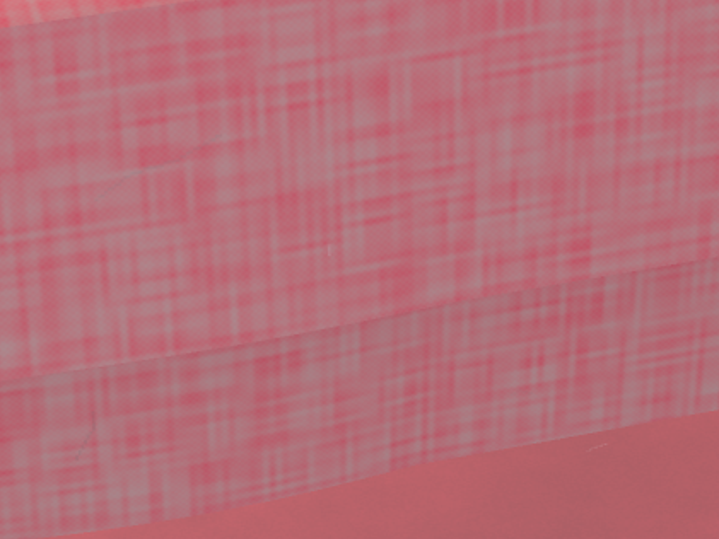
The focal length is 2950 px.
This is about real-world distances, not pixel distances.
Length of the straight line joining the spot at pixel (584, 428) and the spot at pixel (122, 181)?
5.1 in
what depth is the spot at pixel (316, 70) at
19.4 in
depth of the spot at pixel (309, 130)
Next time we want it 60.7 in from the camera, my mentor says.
19.6 in
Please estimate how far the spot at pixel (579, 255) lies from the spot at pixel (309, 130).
2.4 in
